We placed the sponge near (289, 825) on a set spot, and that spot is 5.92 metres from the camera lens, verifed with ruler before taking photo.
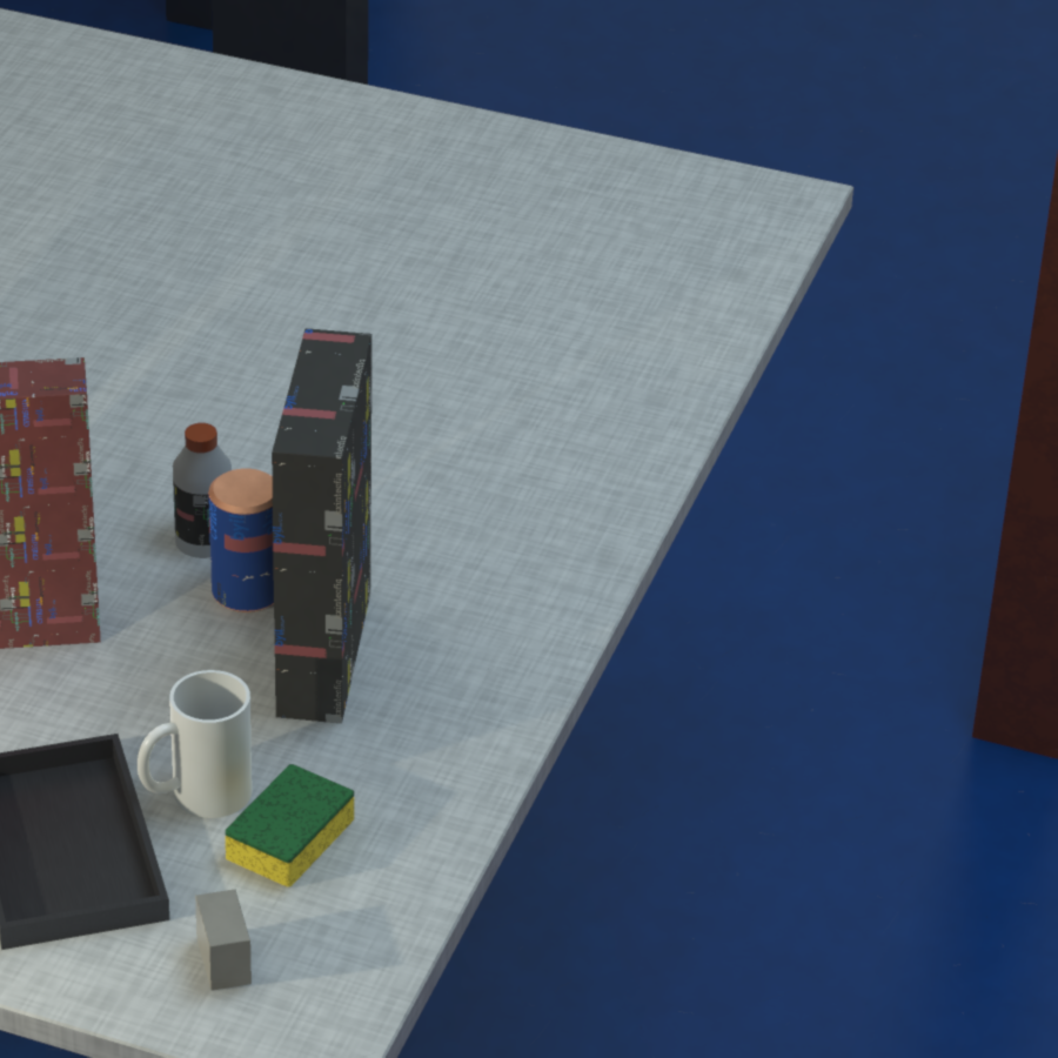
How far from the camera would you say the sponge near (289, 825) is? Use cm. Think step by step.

Distance from the camera ≈ 592.0 cm, as given
Answer: 592.0 cm
